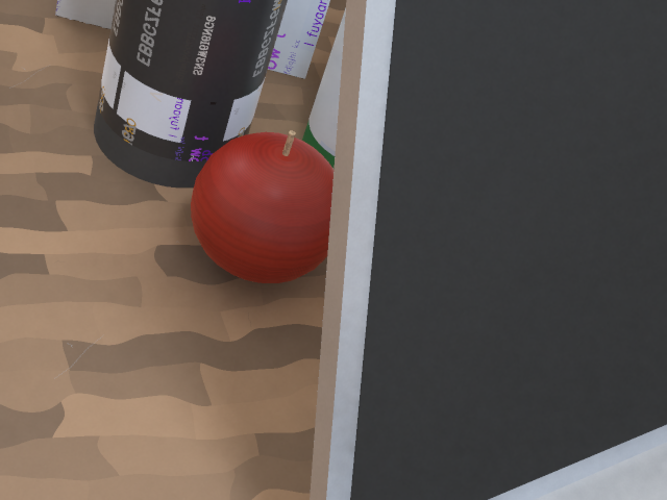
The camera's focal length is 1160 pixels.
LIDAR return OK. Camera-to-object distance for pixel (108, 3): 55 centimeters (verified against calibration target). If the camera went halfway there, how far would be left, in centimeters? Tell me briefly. It works out to 27.5 centimeters.
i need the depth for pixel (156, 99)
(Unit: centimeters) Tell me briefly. 46 centimeters.
